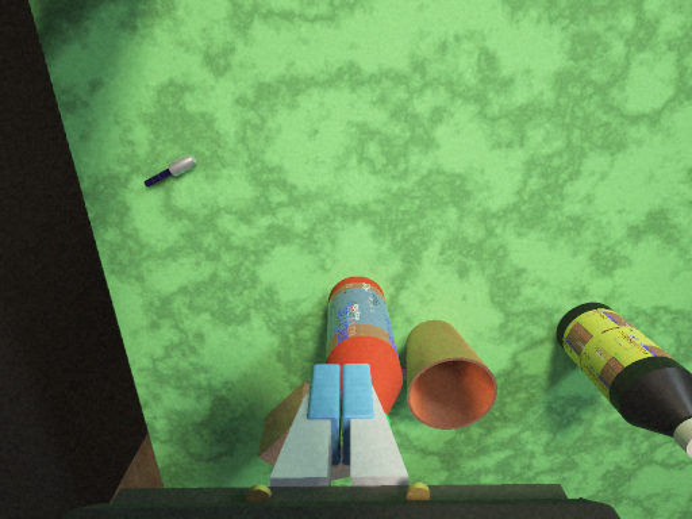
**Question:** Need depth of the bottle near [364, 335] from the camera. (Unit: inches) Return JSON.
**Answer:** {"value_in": 12.8}

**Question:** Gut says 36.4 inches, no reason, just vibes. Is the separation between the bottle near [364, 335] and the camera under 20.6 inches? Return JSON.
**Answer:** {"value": true}

